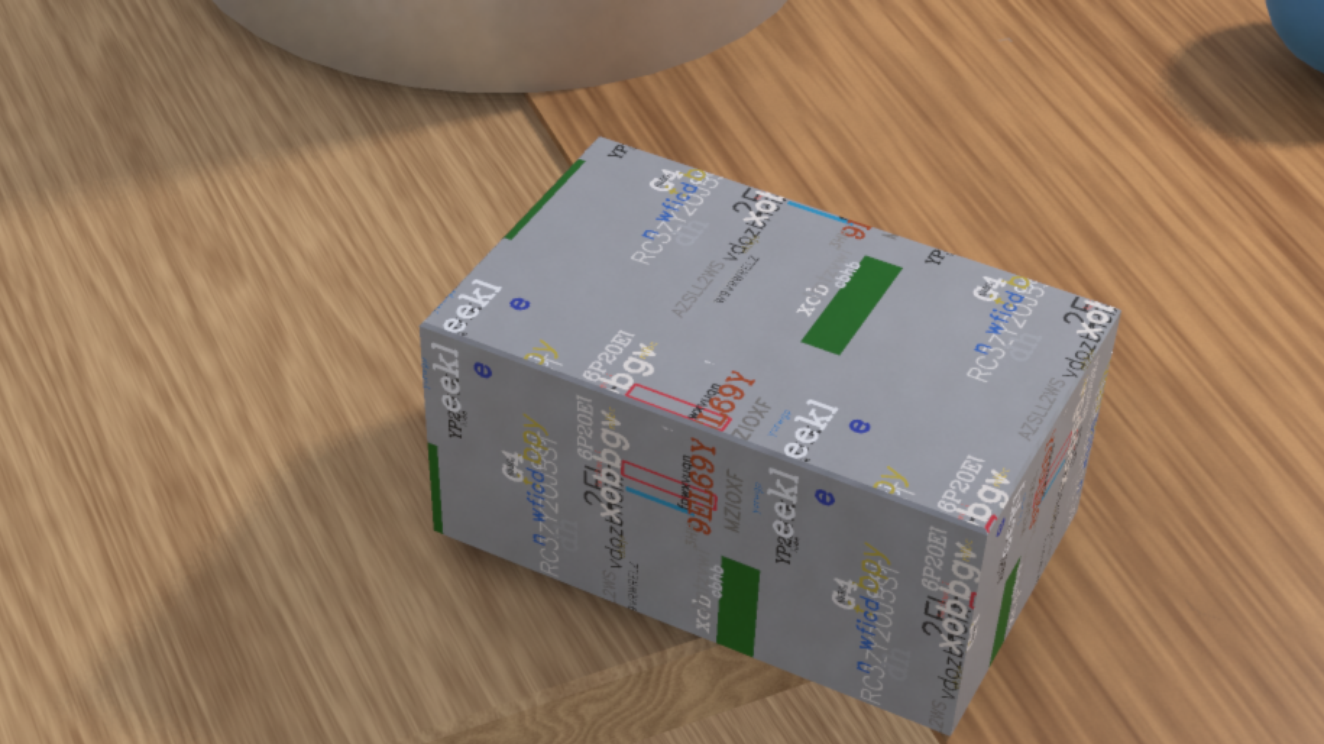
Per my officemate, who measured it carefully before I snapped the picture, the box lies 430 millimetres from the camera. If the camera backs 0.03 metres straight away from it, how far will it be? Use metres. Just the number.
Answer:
0.46
